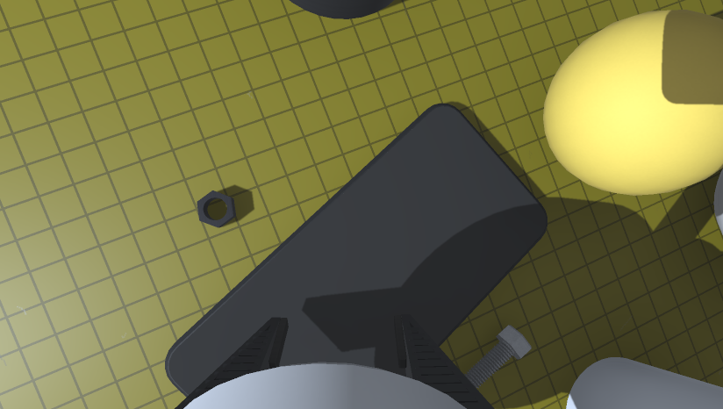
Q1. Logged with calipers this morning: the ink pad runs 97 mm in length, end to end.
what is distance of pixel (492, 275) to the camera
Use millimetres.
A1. 163 mm

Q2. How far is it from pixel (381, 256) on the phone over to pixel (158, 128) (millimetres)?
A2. 104 mm

